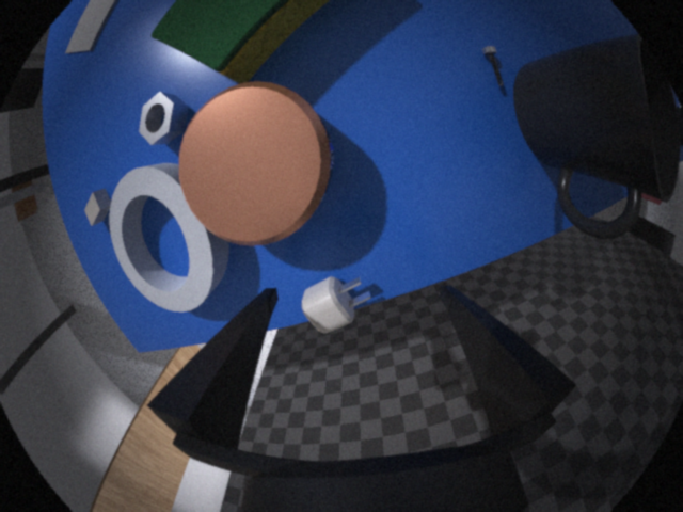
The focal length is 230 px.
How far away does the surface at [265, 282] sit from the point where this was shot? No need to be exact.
About 0.16 m.

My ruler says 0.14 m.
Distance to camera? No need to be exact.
0.14 m.

